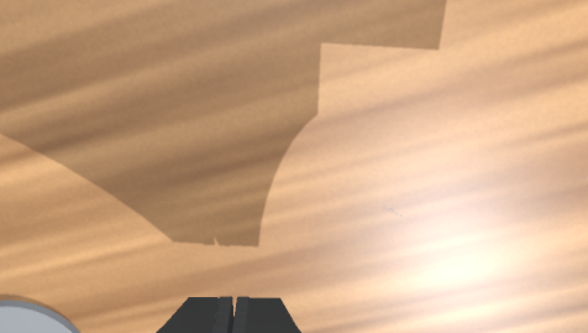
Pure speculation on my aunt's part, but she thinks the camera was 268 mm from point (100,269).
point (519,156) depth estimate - 96 mm
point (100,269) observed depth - 113 mm
